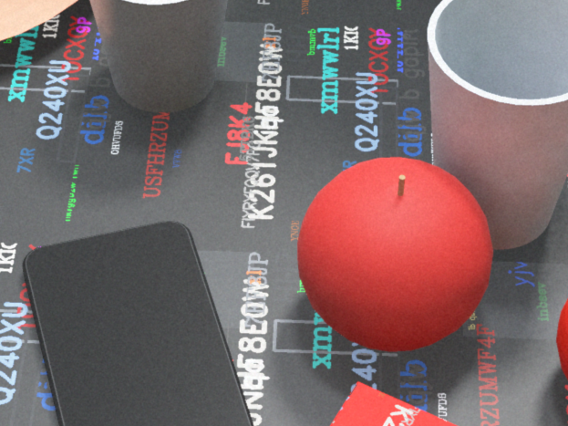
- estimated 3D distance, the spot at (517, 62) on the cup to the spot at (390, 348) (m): 0.149
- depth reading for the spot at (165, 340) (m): 0.713
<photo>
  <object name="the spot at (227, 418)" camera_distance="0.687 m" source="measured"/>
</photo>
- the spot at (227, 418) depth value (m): 0.687
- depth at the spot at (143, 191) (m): 0.779
